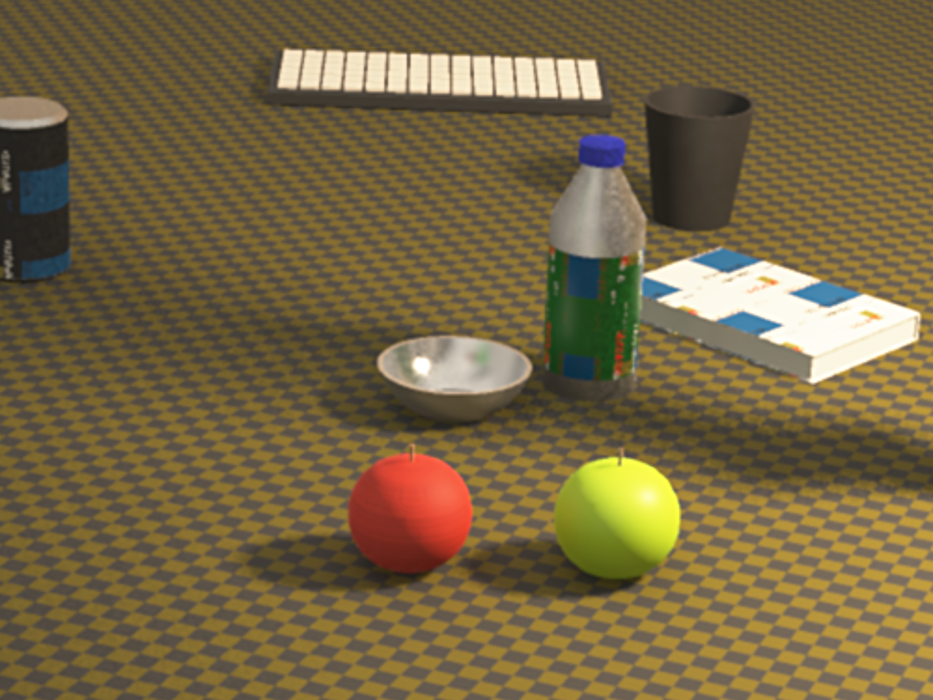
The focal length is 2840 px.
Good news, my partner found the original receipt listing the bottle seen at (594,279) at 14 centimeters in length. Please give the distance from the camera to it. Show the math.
Actual size = 14.0 cm (your figure)
Edges: (587, 400), (602, 134)
Apparent size = √((602 − 587)² + (400 − 134)²) = 266 px
Distance = focal length × actual size ÷ apparent size = 2840 × 14.0 ÷ 266 = 149.5 cm
